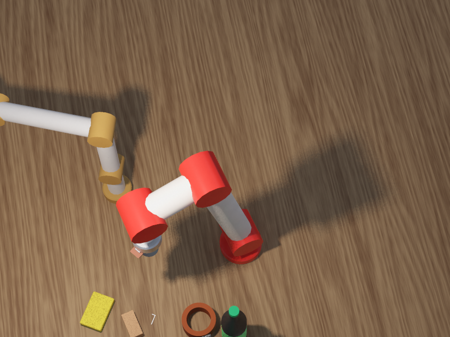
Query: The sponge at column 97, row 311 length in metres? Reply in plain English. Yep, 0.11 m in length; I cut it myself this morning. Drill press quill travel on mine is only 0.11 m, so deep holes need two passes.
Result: The overall length of the sponge at column 97, row 311 works out to 0.11 m.
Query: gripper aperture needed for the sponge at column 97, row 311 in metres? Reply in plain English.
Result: The sponge at column 97, row 311 measures 0.07 m across.
